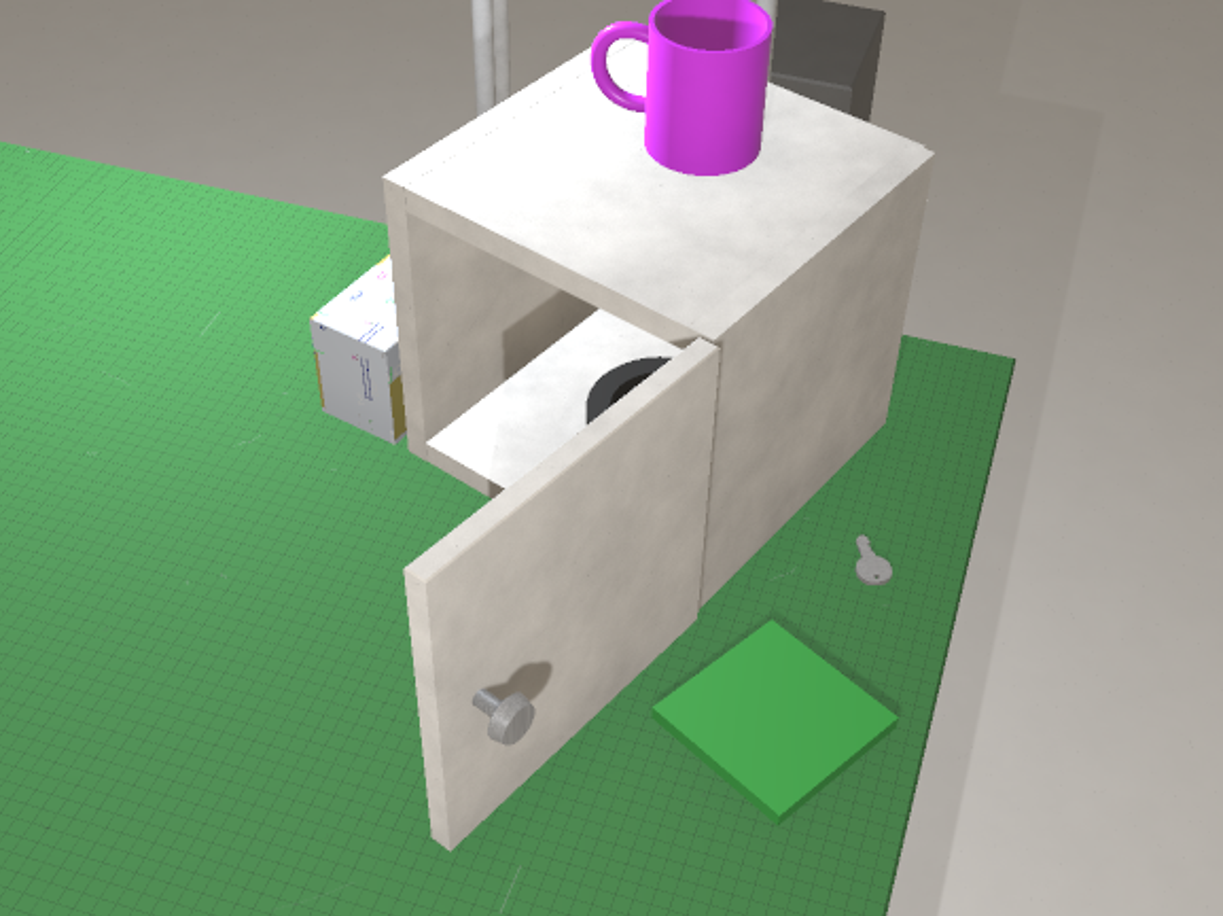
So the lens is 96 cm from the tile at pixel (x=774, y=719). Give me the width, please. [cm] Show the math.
Distance from the camera = 96.0 cm (your figure)
Edge pixels: (712, 664), (839, 773)
Size in the image = sqrt((839 - 712)^2 + (773 - 664)^2) = 167 px
Focal length: about 1630 px
True size = distance from the camera * size in the image / focal length = 96.0 * 167 / 1630 = 9.8 cm
